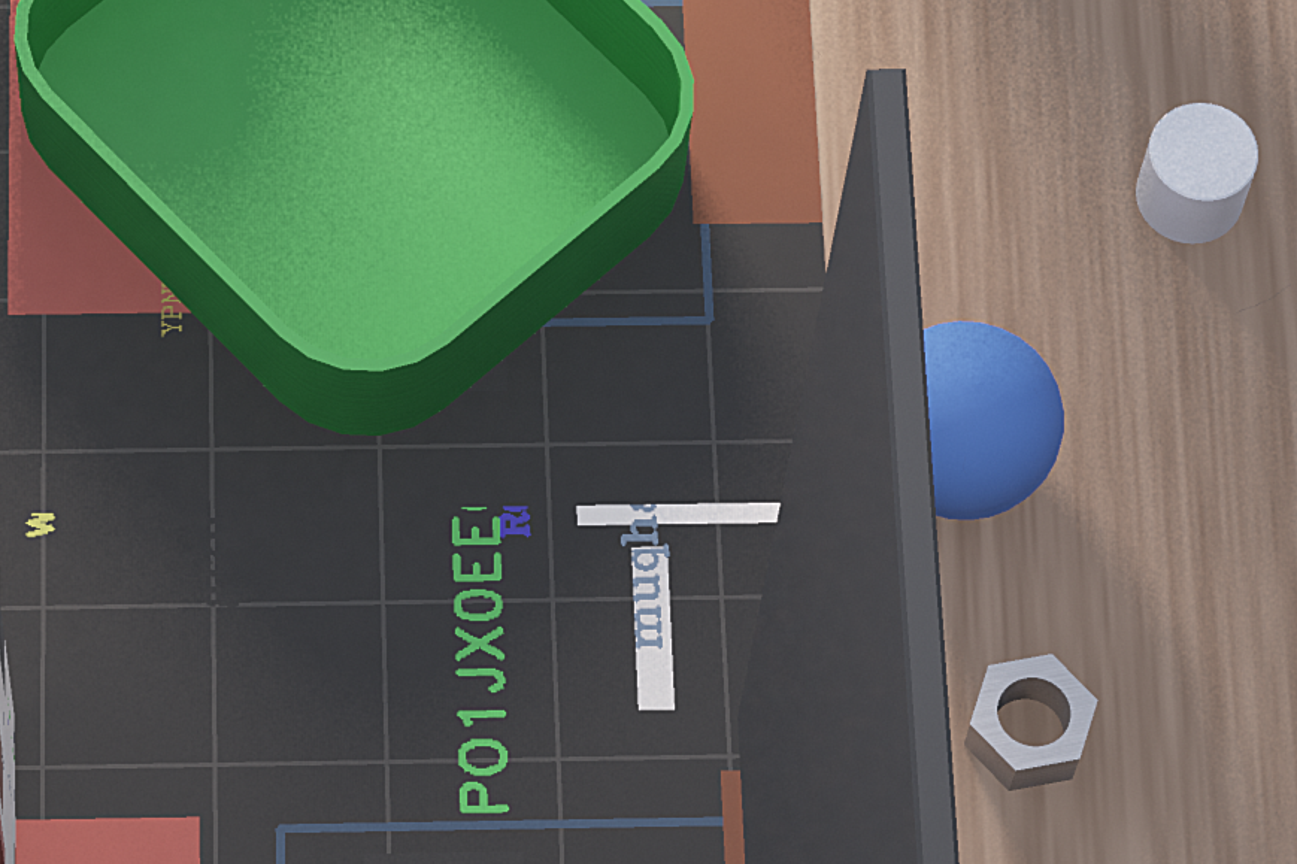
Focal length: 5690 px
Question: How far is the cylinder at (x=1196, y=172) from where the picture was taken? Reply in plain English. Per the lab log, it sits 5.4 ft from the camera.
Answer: It's 5.4 ft away.

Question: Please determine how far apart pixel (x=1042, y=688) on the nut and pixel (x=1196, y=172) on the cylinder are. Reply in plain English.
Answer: 0.5 ft

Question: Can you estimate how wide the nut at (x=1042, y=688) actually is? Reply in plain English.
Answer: 0.1 ft wide.

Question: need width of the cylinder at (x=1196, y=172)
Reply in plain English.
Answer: 0.1 ft wide.

